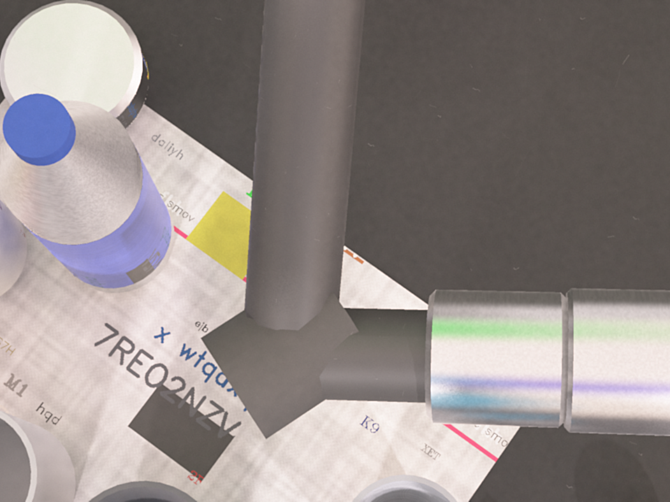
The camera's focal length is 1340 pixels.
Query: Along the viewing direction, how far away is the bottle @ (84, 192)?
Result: Roughly 63.3 cm.
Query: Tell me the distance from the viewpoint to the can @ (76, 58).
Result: Roughly 79.4 cm.
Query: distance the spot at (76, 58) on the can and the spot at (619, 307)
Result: Roughly 36.3 cm.
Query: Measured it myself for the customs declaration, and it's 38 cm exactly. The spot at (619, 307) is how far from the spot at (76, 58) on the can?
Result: 38 cm.
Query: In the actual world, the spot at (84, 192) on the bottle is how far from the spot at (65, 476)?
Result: Roughly 20.4 cm.
